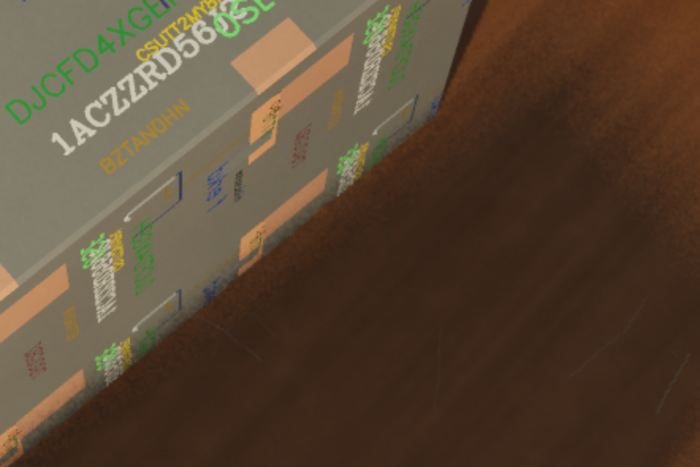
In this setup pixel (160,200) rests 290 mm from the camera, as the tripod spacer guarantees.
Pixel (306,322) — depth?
361 mm.
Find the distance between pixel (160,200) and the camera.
The answer is 290 mm.
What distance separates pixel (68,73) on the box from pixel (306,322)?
Straight line: 93 mm.
